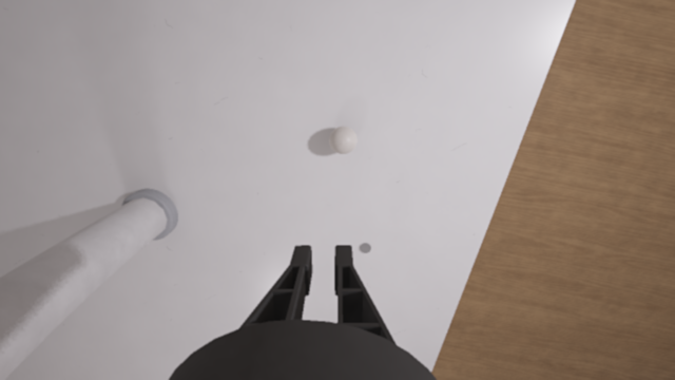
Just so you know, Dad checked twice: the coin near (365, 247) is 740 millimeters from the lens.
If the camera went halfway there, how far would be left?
370 millimeters
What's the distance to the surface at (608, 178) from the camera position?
1659 millimeters
